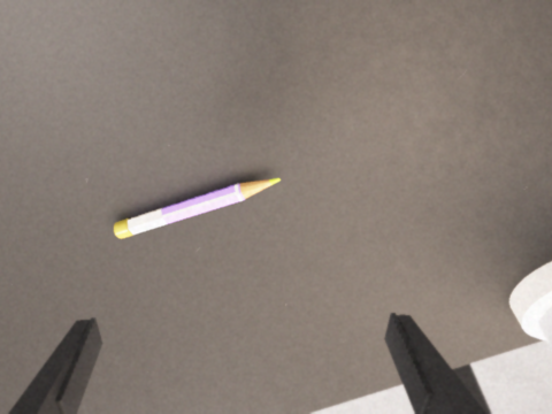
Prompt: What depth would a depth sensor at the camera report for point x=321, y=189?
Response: 21.2cm

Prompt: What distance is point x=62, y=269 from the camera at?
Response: 24.4cm

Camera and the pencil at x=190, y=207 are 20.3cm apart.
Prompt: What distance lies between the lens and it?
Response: 20.3cm

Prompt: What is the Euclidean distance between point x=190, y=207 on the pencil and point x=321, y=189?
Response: 7cm

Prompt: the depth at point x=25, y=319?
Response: 28.1cm

